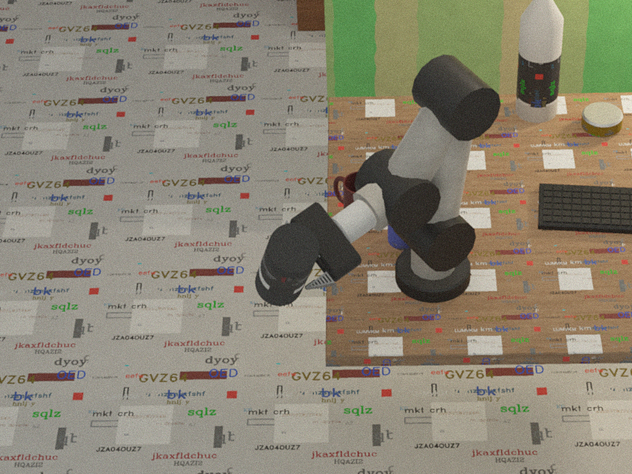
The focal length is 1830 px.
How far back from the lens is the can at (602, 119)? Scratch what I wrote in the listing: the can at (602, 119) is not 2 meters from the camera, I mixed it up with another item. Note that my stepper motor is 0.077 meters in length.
About 3.8 meters
